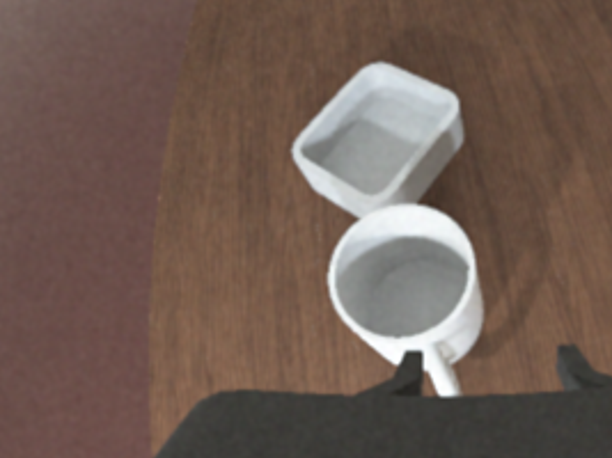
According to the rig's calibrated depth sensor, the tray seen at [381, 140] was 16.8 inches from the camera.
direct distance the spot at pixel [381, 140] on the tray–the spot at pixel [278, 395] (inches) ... 14
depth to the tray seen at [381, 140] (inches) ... 16.8
